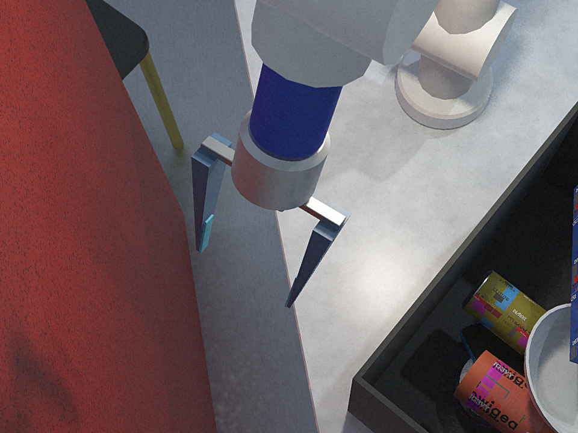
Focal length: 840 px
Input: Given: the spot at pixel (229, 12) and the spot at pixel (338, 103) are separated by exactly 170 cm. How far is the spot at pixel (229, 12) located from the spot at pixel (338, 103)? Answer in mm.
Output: 1700 mm
